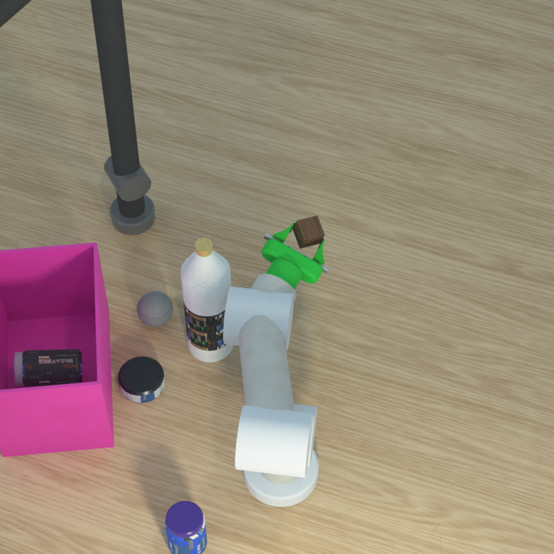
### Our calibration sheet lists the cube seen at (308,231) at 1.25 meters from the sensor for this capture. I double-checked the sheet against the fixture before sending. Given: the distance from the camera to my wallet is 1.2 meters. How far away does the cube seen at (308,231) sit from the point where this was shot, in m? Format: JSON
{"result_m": 1.25}

